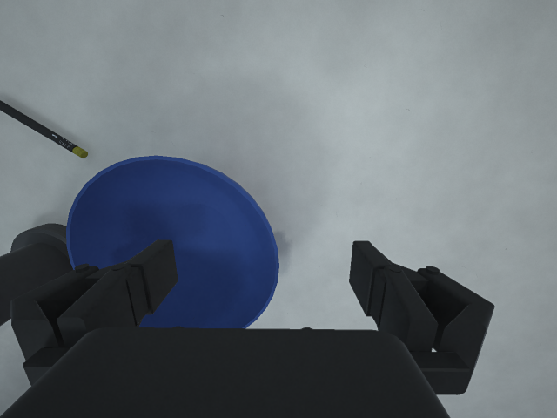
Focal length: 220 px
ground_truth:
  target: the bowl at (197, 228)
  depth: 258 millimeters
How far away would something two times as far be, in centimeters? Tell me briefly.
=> It works out to 51.6 centimeters.
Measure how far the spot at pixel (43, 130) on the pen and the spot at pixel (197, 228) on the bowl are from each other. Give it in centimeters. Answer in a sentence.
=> Measured in 3D, the distance from the spot at pixel (43, 130) on the pen to the spot at pixel (197, 228) on the bowl is 18.3 centimeters.
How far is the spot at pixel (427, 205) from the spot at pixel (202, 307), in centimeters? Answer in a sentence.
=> From the spot at pixel (427, 205) to the spot at pixel (202, 307) it is 28.5 centimeters.
